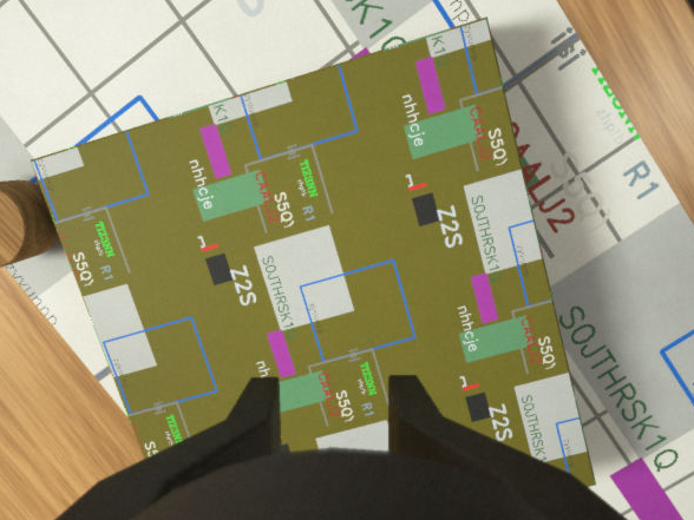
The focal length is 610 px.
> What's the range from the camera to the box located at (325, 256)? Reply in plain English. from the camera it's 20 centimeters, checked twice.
The distance between the lens and the box located at (325, 256) is 20 centimeters.
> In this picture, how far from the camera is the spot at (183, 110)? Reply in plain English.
Relative to the camera, the spot at (183, 110) sits at a depth of 21 centimeters.
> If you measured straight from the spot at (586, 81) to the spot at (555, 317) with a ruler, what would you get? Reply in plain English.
A straight line from the spot at (586, 81) to the spot at (555, 317) would be 8 centimeters long.
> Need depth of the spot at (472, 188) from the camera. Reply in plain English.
In camera coordinates, the spot at (472, 188) has a depth of 20 centimeters.
